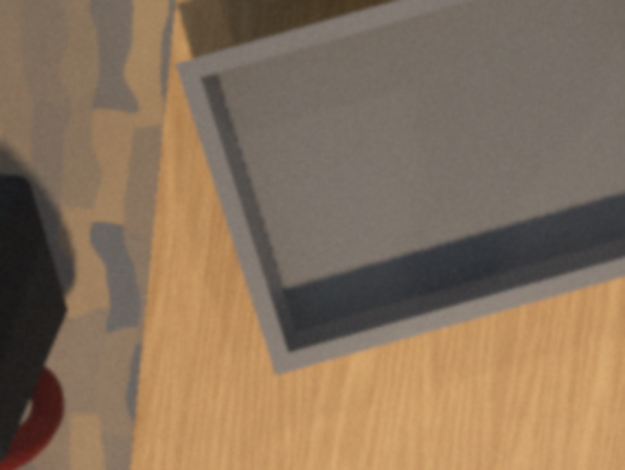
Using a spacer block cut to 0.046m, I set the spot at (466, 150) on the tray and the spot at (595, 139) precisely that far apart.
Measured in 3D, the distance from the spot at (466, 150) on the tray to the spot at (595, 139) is 0.046m.
